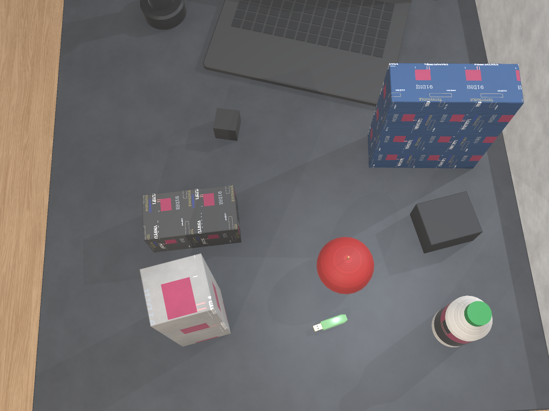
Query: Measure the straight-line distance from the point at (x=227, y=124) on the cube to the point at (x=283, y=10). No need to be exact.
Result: Straight line: 0.25 meters.
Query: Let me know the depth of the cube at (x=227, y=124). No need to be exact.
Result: Depth: 0.91 meters.
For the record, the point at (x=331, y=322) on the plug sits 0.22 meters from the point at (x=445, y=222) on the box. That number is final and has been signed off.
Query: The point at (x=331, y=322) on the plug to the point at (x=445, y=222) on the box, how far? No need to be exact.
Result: Using the given value, 0.22 meters.
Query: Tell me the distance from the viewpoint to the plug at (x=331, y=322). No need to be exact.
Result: 0.84 meters from the camera.
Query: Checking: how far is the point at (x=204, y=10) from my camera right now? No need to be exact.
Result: 1.03 meters from the camera.
